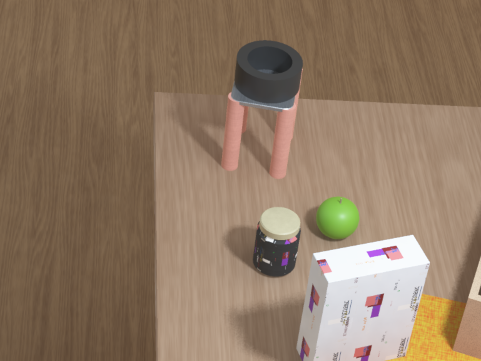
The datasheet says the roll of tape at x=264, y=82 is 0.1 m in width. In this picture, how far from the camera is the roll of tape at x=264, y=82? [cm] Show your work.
Actual size = 10.0 cm (as stated)
Edge pixels: (235, 67), (300, 76)
Size in pixels = √((300 − 235)² + (76 − 67)²) = 66 px
Focal length ≈ 1330 px
Distance from the camera = focal length × actual size ÷ size in pixels = 1330 × 10.0 ÷ 66 = 201.5 cm
